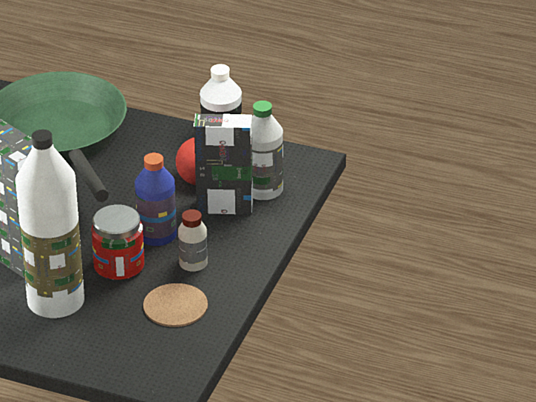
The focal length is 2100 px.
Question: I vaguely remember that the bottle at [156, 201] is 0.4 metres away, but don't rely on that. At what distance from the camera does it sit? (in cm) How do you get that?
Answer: True size ≈ 6.0 cm
Opposite edges: (136, 200), (174, 198)
Apparent size = sqrt((174 - 136)^2 + (200 - 198)^2) = 38 px
Depth = focal length * true size / apparent size = 2100 * 6.0 / 38 = 331.6 cm
